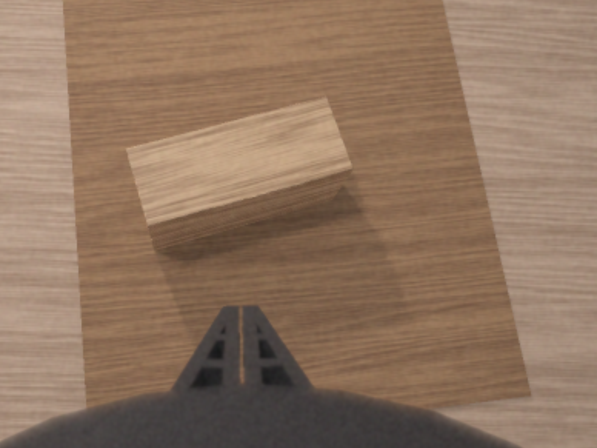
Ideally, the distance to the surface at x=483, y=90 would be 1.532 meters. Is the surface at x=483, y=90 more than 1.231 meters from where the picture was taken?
No.
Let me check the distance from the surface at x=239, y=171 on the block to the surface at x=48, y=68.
Approx. 0.175 meters.
